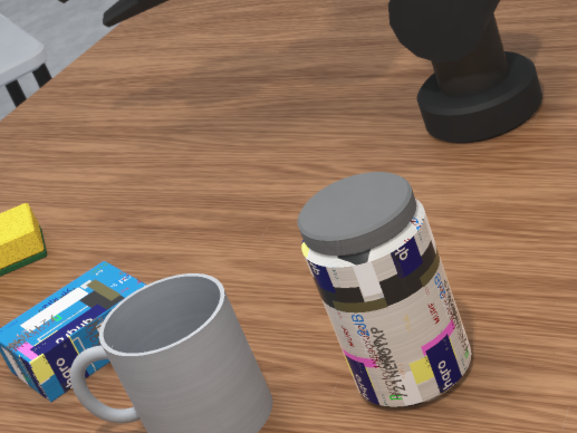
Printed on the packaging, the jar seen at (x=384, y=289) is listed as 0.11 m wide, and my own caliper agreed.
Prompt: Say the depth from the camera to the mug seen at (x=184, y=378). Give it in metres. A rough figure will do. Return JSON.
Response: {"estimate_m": 1.24}

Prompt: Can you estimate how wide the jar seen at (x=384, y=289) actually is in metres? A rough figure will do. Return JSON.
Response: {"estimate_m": 0.11}

